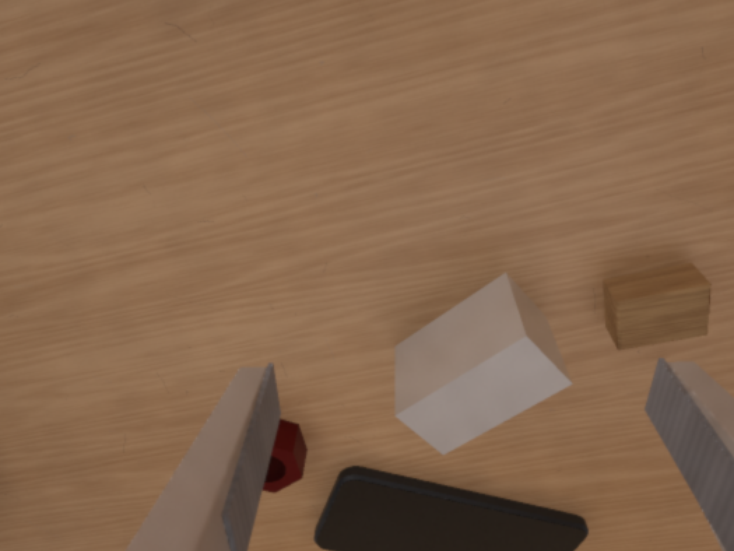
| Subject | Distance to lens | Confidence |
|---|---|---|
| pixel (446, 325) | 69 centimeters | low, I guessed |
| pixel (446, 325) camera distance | 22 centimeters. |
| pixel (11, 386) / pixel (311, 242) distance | 16 centimeters. |
